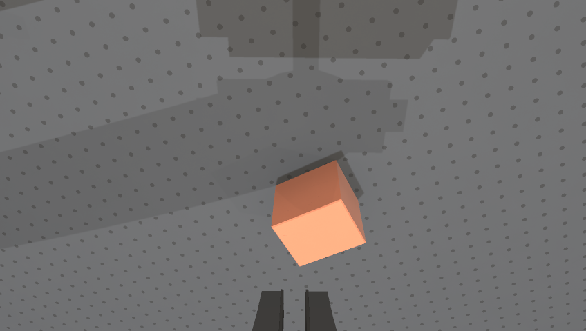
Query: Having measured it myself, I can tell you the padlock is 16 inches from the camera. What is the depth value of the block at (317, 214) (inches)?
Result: 10
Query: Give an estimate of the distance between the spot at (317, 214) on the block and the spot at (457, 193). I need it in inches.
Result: 5
